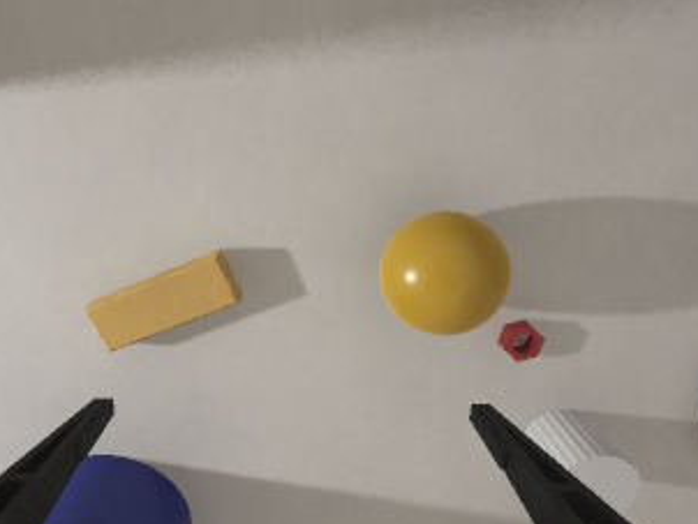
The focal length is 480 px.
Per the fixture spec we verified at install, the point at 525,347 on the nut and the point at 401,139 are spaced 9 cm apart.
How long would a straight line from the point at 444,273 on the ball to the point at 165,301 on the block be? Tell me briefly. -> 9.5 cm
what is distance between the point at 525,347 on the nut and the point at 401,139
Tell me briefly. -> You said it's 9 cm.
